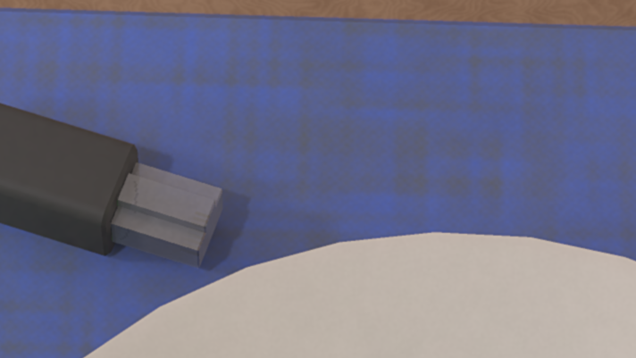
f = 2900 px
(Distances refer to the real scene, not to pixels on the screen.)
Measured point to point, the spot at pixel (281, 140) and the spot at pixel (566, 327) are 6.3 cm apart.
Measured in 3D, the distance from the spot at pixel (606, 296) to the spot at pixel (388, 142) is 5.4 cm.
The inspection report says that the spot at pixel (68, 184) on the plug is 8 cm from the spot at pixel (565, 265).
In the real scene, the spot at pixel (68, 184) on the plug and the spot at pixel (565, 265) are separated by 8 cm, point to point.
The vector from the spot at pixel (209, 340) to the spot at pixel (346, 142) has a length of 5.4 cm.
